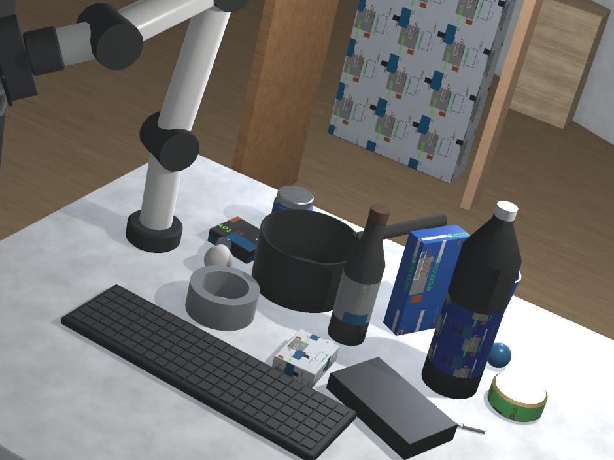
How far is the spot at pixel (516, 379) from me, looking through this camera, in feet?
about 5.8 ft
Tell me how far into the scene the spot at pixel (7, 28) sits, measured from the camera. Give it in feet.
about 5.2 ft
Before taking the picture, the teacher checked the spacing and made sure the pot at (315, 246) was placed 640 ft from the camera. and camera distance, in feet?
640 ft can't be right. It looks like about 6.6 ft.
